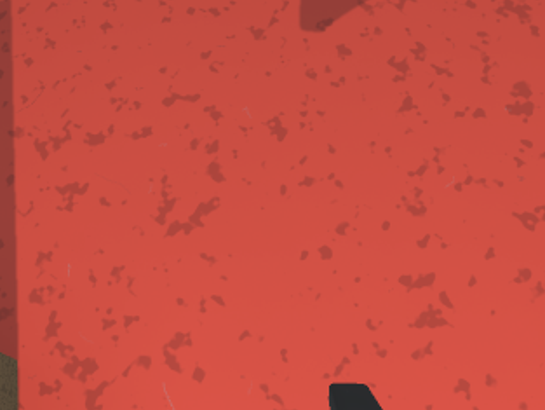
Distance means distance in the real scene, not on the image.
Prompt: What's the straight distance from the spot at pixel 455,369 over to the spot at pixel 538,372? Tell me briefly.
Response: It's about 1.8 cm.

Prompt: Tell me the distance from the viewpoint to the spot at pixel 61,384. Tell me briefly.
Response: Looks like 18.4 cm.

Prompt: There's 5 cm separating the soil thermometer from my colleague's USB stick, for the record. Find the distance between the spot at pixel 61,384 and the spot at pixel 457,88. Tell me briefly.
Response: Roughly 12.8 cm in a straight line.

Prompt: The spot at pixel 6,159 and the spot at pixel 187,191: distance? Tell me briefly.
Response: I'd say 5.3 cm.

